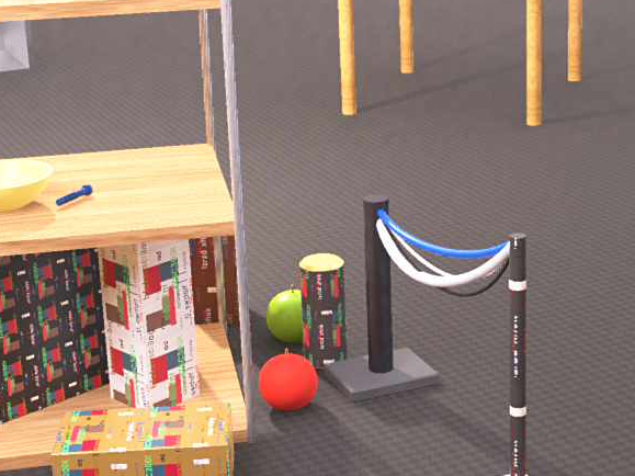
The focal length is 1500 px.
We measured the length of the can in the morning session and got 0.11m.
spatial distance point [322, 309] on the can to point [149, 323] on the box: 0.19m
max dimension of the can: 0.11m
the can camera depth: 1.48m
